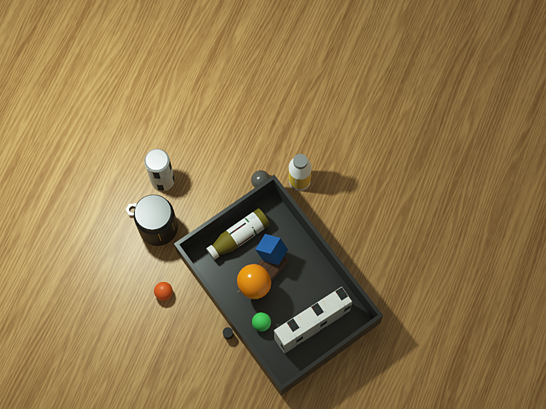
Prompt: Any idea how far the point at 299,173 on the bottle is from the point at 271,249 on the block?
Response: Around 0.17 m.

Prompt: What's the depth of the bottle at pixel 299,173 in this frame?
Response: Around 2.45 m.

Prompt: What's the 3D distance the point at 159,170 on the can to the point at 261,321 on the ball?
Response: Around 0.38 m.

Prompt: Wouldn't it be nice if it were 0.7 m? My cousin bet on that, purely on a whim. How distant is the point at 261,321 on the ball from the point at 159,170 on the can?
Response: Around 0.38 m.

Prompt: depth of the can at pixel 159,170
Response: Around 2.43 m.

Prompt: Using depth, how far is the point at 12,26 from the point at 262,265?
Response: Around 0.82 m.

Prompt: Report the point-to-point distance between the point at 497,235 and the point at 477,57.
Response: Around 0.42 m.

